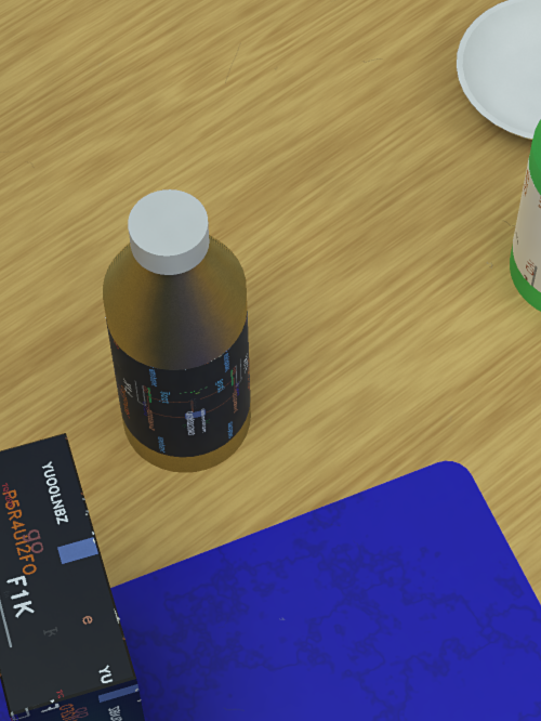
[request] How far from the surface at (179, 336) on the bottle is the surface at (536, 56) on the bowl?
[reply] 0.3 metres
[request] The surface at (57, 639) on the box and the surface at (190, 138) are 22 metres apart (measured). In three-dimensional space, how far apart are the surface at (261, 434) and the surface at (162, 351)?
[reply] 0.112 metres
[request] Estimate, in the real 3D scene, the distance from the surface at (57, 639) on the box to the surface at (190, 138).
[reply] I think there's been a mix-up: it looks like 0.361 metres, not 22 metres.
